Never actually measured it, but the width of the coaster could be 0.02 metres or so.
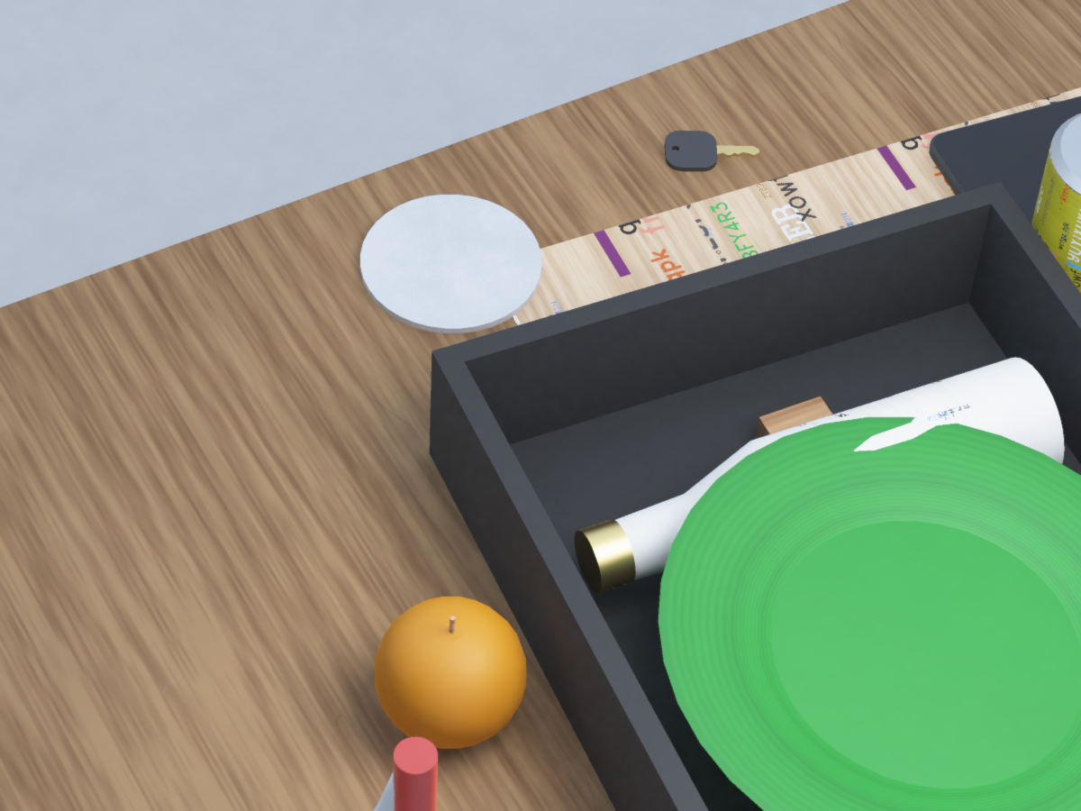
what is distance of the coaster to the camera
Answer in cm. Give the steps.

Physical size ≈ 9.1 cm
Edges: (360, 264), (540, 264)
Apparent size = 540 - 360 = 180 px
Focal length ≈ 3030 px
Distance = focal length * physical size / apparent size = 3030 * 9.1 / 180 = 153.2 cm
